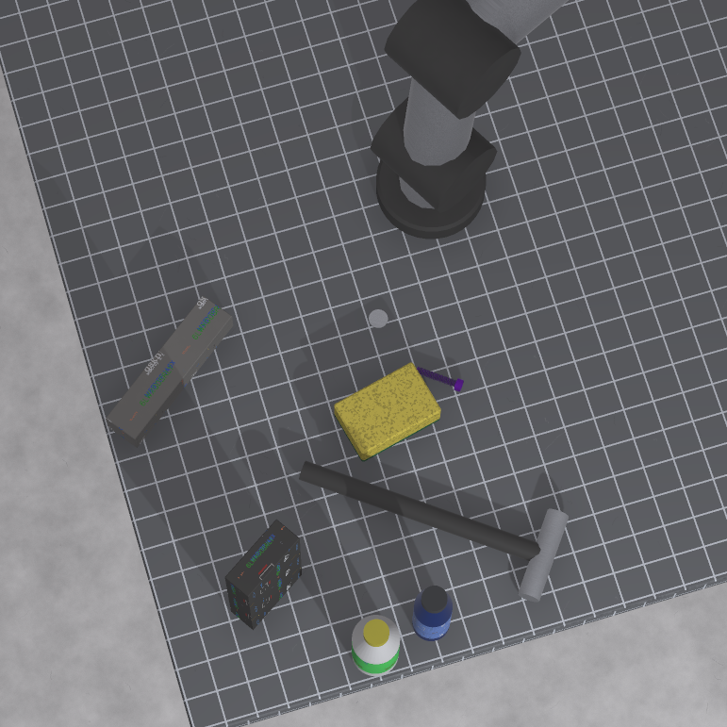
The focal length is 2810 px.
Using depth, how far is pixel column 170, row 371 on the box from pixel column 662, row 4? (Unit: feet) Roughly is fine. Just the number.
3

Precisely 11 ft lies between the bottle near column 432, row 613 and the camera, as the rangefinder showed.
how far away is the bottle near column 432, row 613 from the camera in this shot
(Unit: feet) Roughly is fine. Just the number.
11

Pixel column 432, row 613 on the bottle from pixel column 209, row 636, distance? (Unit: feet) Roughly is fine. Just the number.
1

